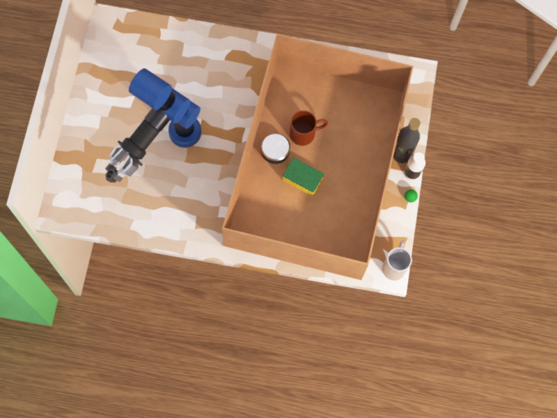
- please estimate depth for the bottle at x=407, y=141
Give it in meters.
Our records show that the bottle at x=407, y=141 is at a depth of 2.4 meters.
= 2.4
